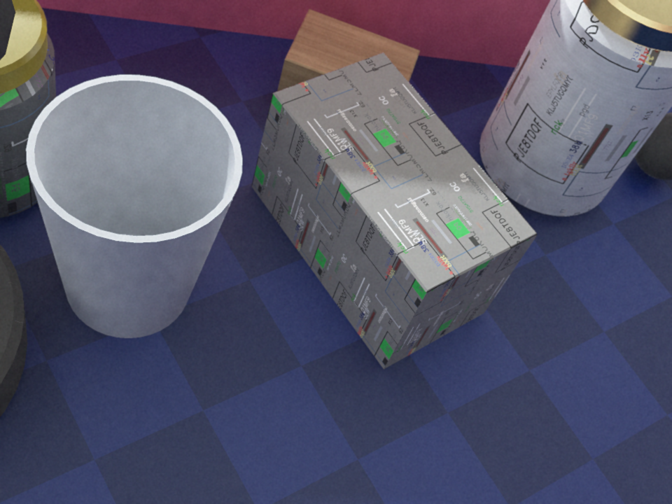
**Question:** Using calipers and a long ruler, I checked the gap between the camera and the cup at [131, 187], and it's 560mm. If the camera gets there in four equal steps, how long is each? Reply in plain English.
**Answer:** Going by the figure you gave, it's 140mm.

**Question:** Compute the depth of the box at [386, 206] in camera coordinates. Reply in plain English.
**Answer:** 531mm.

